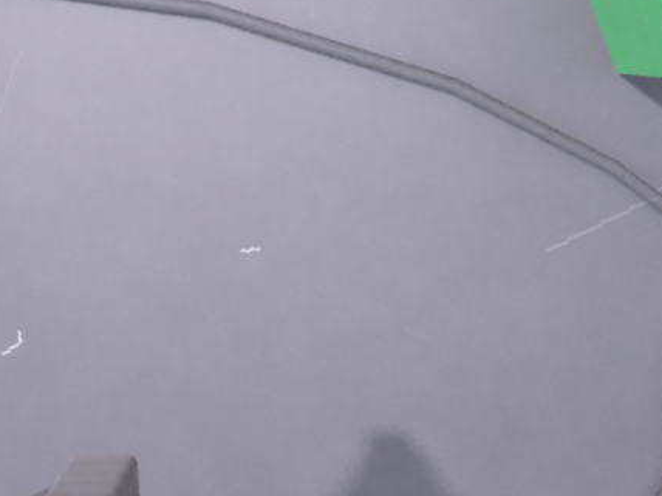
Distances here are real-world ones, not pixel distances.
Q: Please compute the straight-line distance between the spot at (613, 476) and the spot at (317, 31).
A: About 12.8 cm.
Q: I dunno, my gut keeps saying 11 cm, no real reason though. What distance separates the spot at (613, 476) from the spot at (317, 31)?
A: About 12.8 cm.
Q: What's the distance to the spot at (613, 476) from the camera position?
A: About 20.7 cm.
